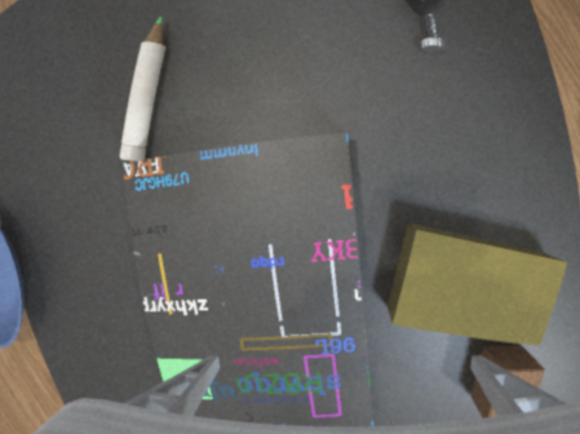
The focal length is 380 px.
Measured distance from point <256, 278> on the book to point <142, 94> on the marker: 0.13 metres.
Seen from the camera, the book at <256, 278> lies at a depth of 0.205 metres.
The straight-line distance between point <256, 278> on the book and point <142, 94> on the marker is 0.13 metres.
